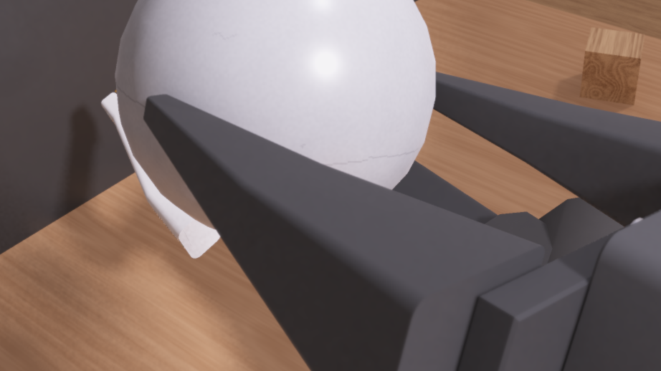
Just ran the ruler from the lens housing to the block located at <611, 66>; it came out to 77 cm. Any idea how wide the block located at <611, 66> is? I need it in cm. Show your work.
Distance from the camera = 77.0 cm (your figure)
Edge pixels: (583, 61), (638, 69)
Apparent size = √((638 - 583)² + (69 - 61)²) = 56 px
Focal length ≈ 960 px
Real size = distance from the camera · apparent size / focal length = 77.0 · 56 / 960 = 4.5 cm
